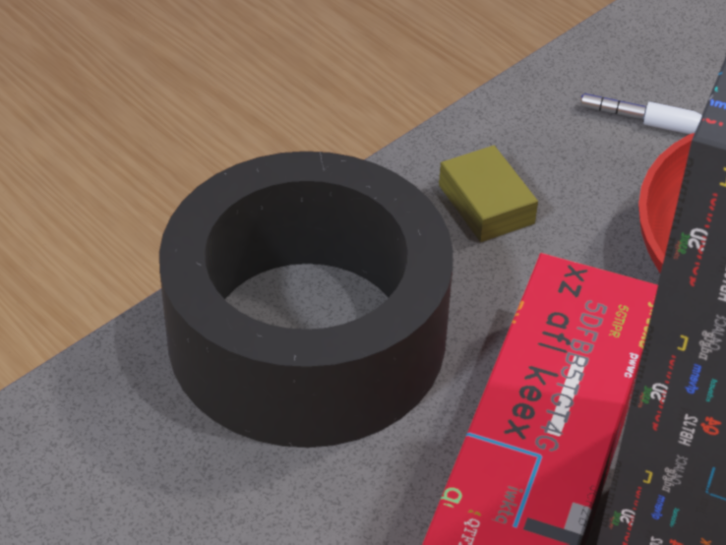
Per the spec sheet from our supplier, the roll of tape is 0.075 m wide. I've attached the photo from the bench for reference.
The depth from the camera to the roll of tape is 0.391 m.
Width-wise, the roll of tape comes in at 0.075 m.
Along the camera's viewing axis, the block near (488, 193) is 0.468 m out.
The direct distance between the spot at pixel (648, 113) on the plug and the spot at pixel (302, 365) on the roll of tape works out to 0.17 m.
